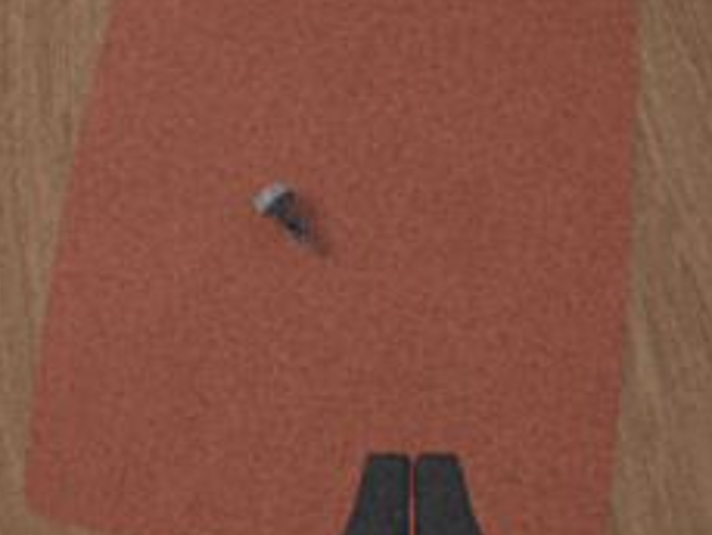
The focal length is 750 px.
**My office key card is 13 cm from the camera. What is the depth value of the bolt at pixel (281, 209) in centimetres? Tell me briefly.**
About 44 cm.

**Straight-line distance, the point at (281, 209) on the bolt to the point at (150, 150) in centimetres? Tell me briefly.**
Somewhere around 11 cm.

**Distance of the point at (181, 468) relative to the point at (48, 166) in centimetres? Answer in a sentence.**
It's about 23 cm.

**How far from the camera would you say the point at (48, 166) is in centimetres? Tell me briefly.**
About 50 cm.

